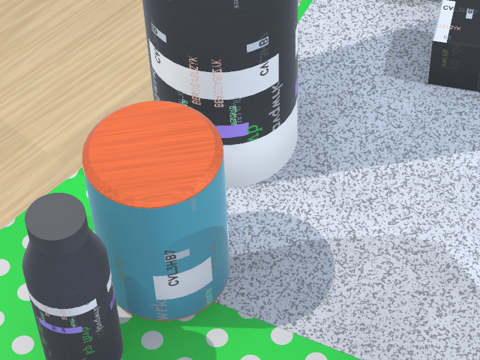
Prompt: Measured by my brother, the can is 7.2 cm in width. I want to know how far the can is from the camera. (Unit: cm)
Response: ~68.5 centimetres

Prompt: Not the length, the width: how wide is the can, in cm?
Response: 7.2 centimetres

